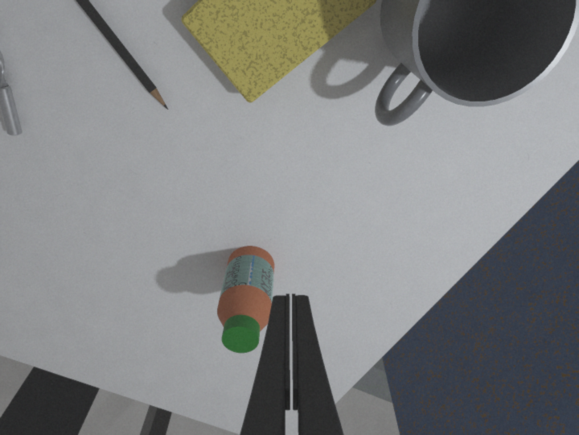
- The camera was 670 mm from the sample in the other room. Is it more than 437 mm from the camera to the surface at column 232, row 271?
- no
